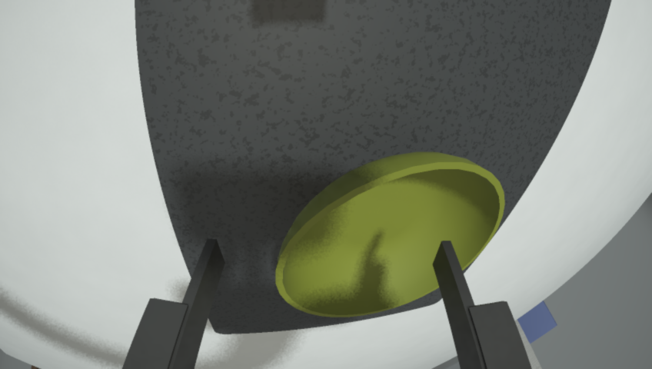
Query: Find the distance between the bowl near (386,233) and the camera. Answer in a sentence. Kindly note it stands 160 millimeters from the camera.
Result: The depth is 160 millimeters.
